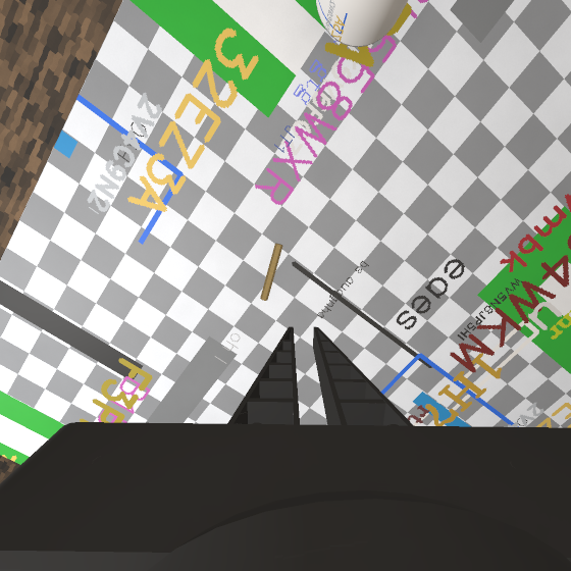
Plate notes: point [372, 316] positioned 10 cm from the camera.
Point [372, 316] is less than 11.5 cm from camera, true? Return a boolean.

True

